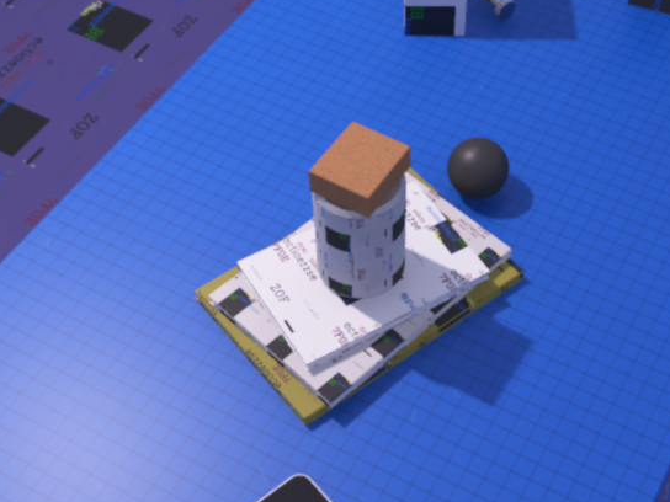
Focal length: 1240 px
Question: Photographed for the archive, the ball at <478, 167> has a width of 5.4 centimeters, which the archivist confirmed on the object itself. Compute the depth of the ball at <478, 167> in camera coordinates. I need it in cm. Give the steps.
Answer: Physical span = 5.4 cm, as given
Opposite edges: (456, 146), (499, 189)
Span in pixels = √((499 − 456)² + (189 − 146)²) = 61 px
Depth = focal length × physical span ÷ span in pixels = 1240 × 5.4 ÷ 61 = 109.8 cm
